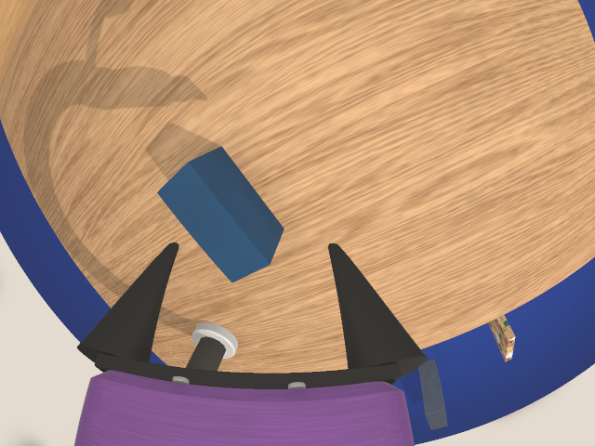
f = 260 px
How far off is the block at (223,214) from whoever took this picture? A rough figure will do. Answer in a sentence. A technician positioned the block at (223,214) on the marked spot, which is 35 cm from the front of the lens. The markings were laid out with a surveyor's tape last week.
No need to estimate: it's 35 cm.

